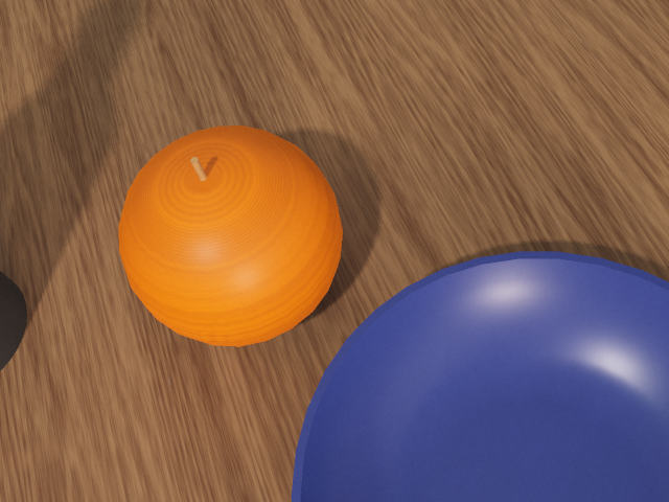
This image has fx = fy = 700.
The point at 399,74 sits 0.349 m from the camera.
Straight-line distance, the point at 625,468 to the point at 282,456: 0.122 m.
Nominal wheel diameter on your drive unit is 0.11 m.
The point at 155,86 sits 0.367 m from the camera.
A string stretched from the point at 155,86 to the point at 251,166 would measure 0.156 m.
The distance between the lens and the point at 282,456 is 0.264 m.
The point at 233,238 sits 0.229 m from the camera.
